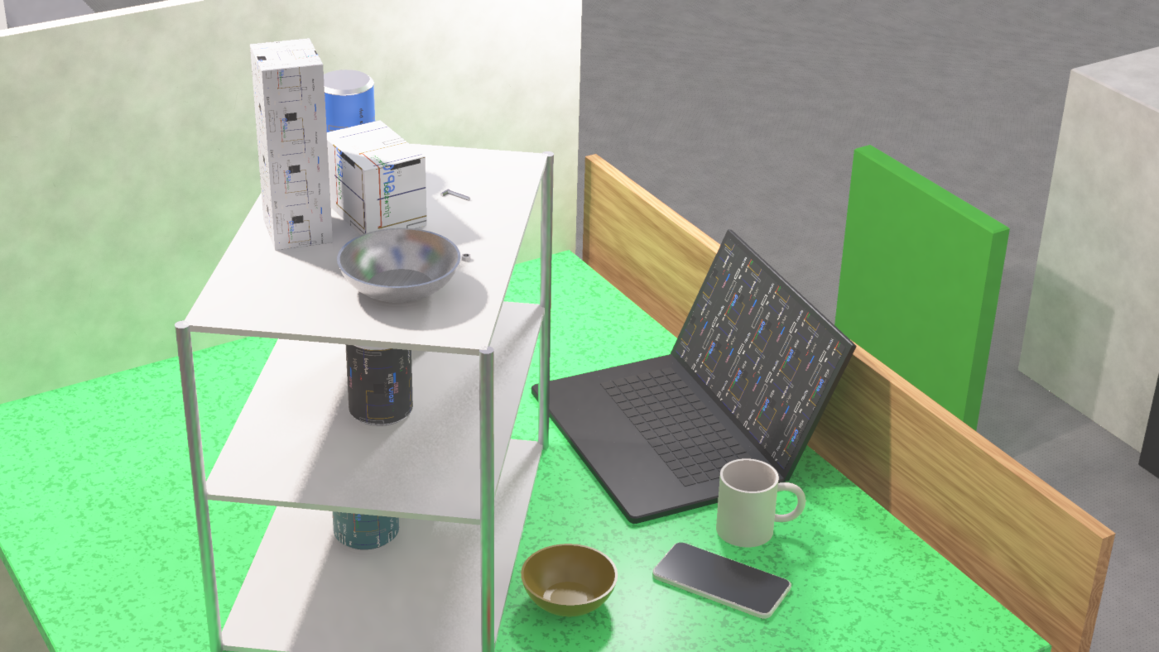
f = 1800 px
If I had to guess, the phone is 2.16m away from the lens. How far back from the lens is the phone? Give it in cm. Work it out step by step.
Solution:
Real size ≈ 15.6 cm
Endpoints: (662, 558), (780, 601)
Size in pixels = √((780 − 662)² + (601 − 558)²) = 126 px
Distance = focal length × real size / size in pixels = 1800 × 15.6 / 126 = 222.9 cm
